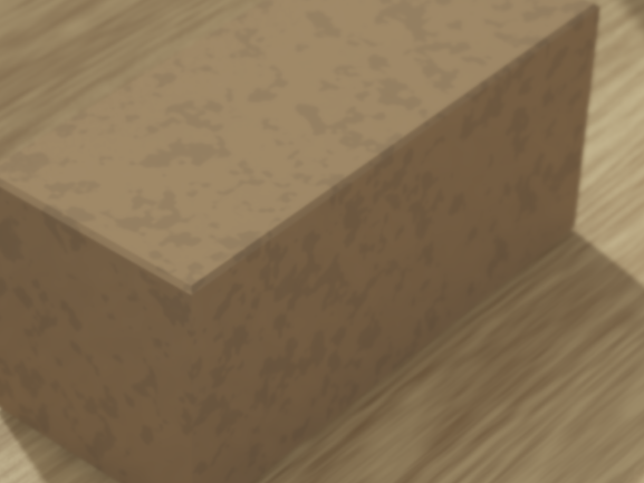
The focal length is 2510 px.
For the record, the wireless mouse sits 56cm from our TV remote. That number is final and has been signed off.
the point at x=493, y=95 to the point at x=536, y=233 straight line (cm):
4
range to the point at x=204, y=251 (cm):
35
